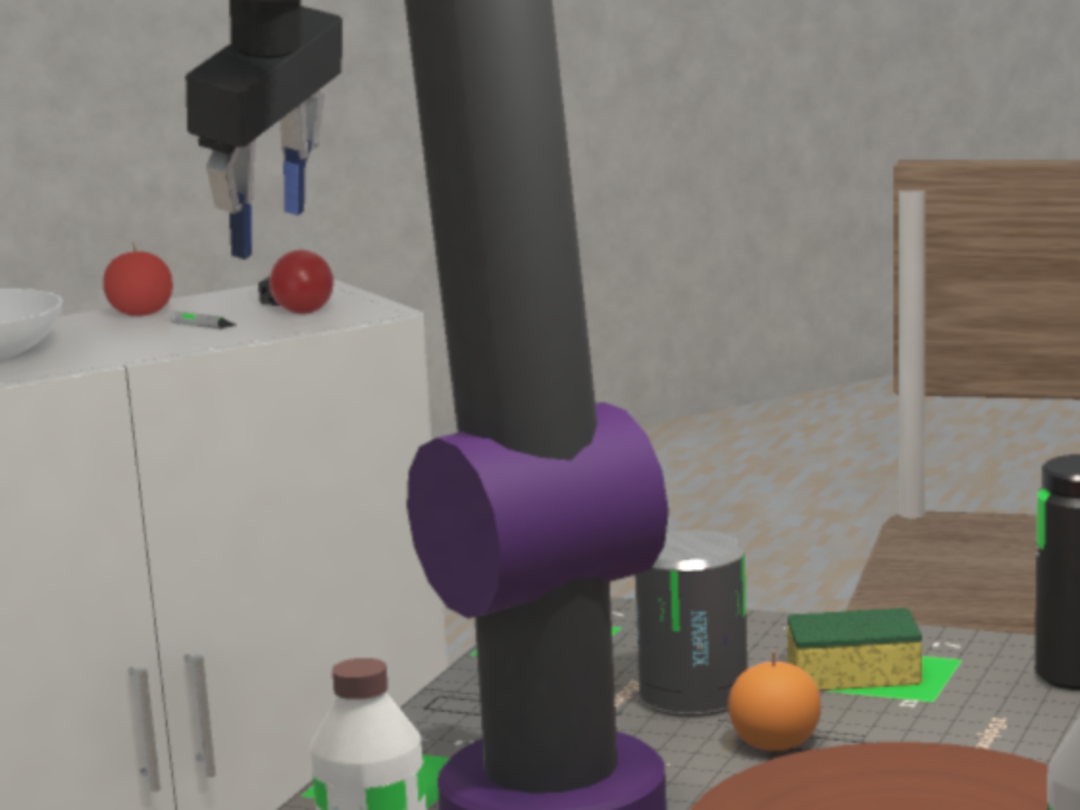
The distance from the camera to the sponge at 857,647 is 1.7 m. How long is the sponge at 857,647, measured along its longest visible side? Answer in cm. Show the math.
Distance ≈ 170.0 cm (as stated)
Endpoints: (787, 653), (920, 645)
Size in pixels = √((920 − 787)² + (653 − 645)²) = 133 px
Focal length ≈ 2470 px
Physical size = distance × size in pixels / focal length = 170.0 × 133 / 2470 = 9.2 cm
